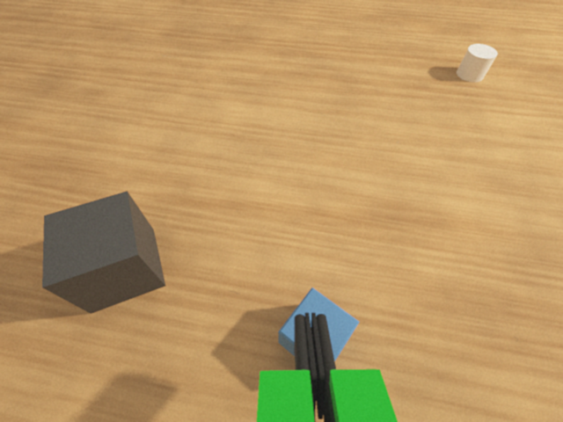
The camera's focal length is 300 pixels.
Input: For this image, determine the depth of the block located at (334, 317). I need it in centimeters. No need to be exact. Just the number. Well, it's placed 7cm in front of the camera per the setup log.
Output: 7
